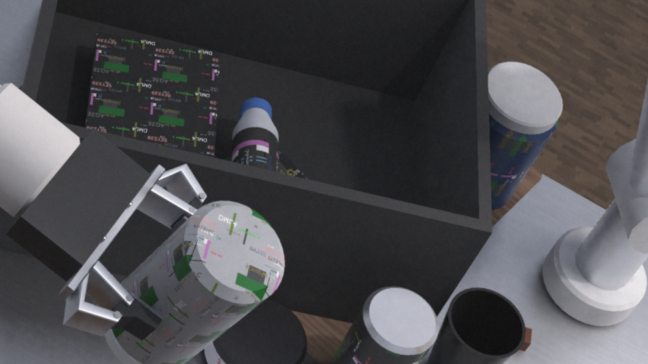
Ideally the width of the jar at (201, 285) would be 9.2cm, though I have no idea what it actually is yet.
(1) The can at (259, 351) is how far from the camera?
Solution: ~133.2cm
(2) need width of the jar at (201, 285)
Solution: ~7cm
